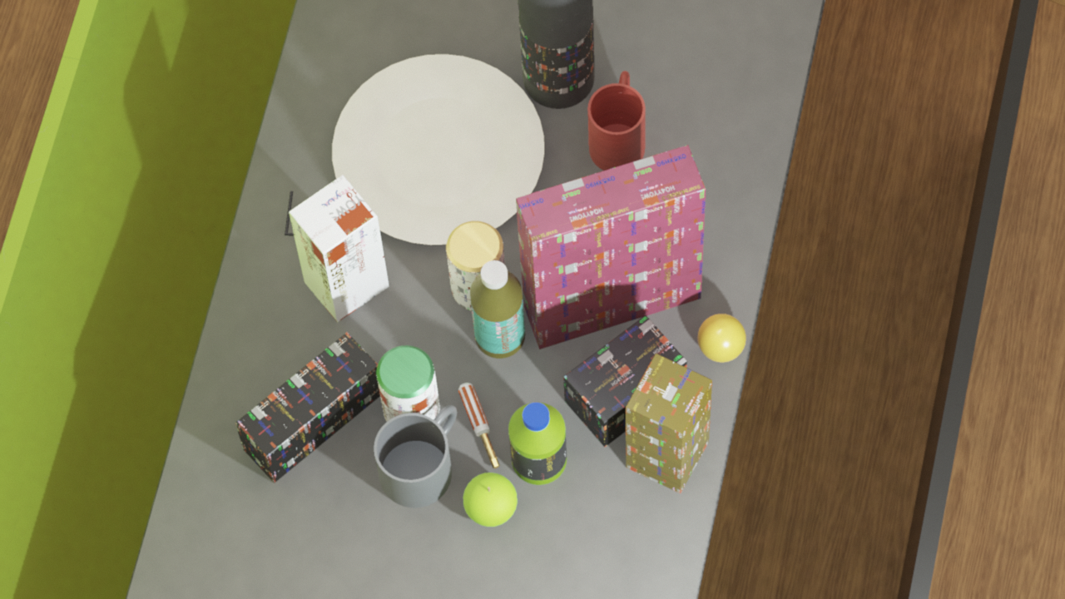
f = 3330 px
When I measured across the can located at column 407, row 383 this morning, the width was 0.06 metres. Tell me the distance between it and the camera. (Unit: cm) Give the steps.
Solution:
Real span = 6.0 cm (given)
Edge pixels: (378, 387), (435, 379)
Apparent span = √((435 - 378)² + (387 - 379)²) = 58 px
Depth = focal length × real span / apparent span = 3330 × 6.0 / 58 = 344.5 cm
